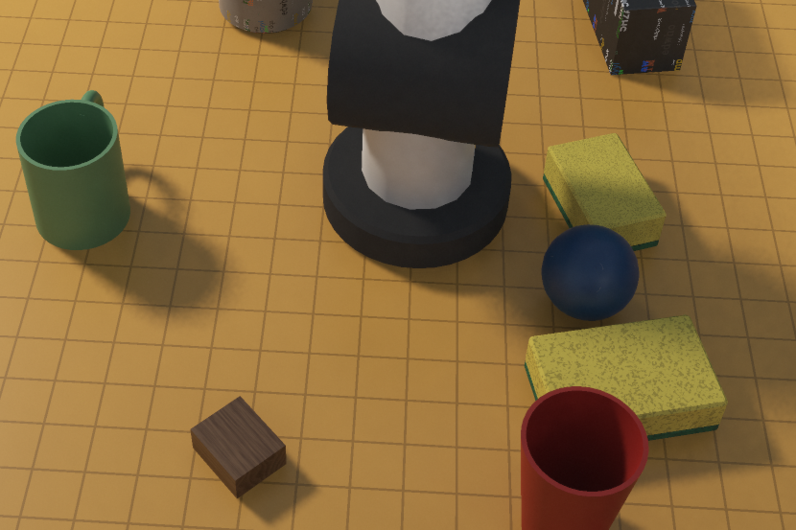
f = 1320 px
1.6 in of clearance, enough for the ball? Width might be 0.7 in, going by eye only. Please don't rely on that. no
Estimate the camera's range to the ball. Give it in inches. 34.6 in
